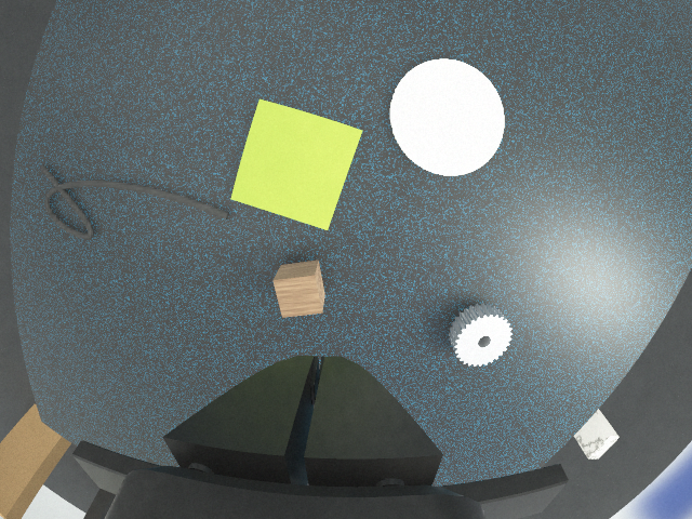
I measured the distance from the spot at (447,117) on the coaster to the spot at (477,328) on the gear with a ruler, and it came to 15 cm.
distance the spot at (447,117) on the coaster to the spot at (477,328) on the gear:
15 cm
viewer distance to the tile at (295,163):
20 cm
